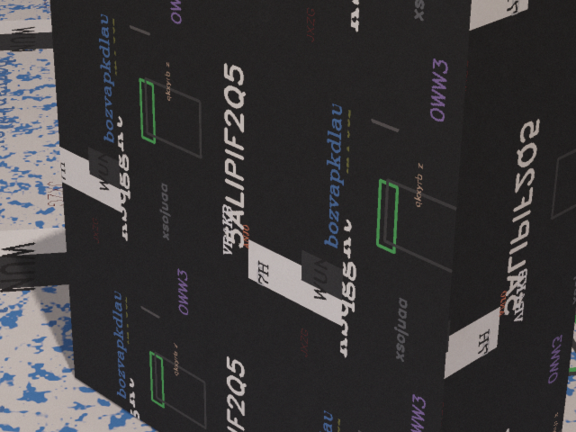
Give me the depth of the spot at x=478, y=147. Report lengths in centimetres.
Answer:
36.6 cm
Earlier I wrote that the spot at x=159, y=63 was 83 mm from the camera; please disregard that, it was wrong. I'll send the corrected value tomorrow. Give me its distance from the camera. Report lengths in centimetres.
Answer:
43.8 cm
